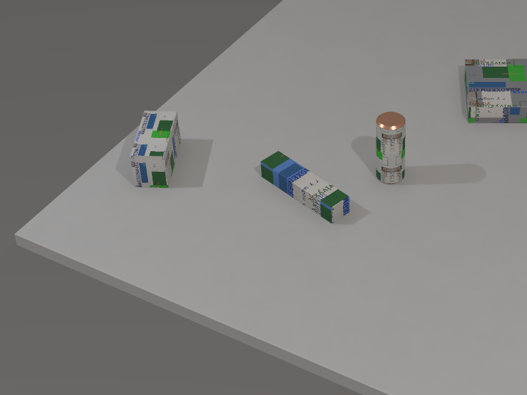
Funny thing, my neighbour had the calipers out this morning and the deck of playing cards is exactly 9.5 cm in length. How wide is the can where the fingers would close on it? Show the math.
Depth ≈ 228.8 cm
Endpoints: (377, 147), (405, 148)
Apparent size = sqrt((405 - 377)^2 + (148 - 147)^2) = 28 px
Focal length ≈ 1260 px
Real size = depth * apparent size / focal length = 228.8 * 28 / 1260 = 5.1 cm
